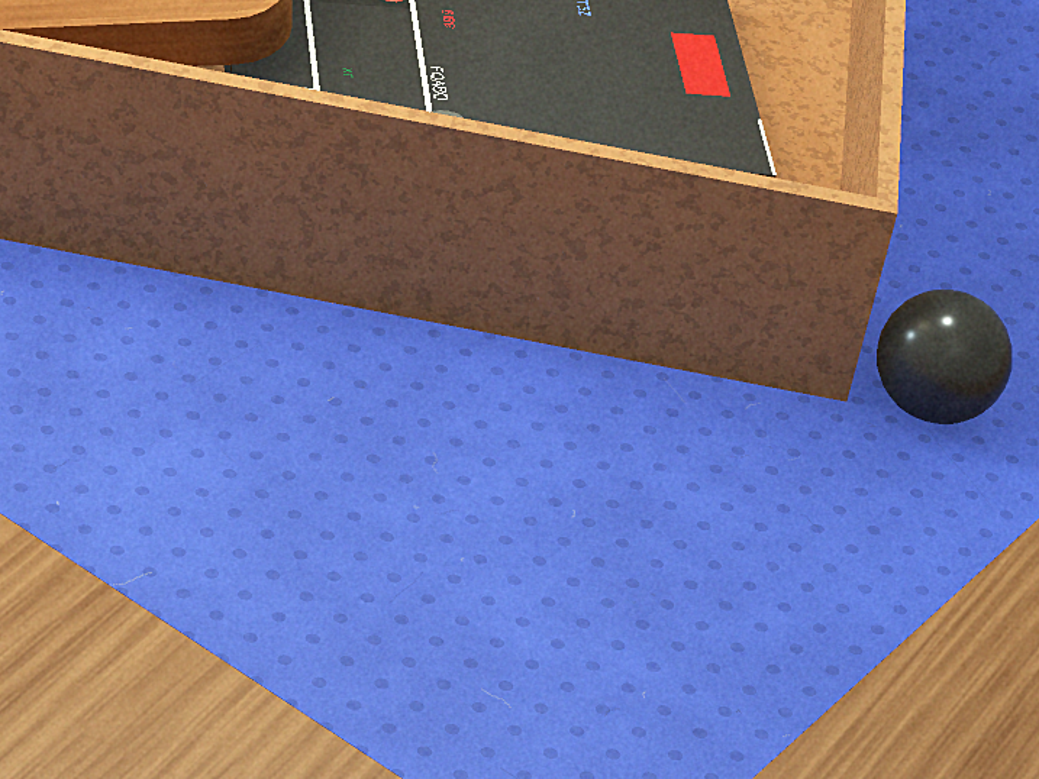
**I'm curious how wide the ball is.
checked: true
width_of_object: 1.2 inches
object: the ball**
1.2 inches

